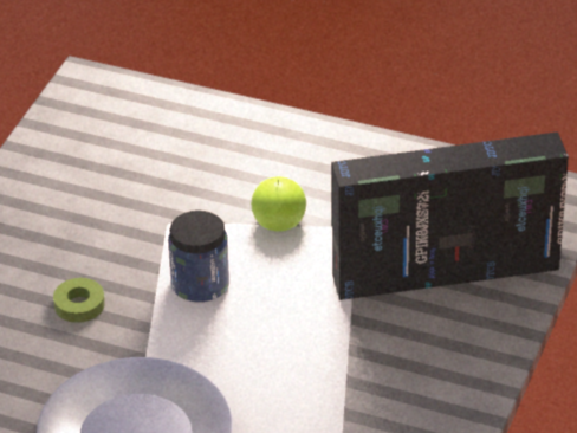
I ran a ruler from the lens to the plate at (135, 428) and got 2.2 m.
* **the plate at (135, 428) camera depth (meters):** 2.2
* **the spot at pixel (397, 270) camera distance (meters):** 2.32
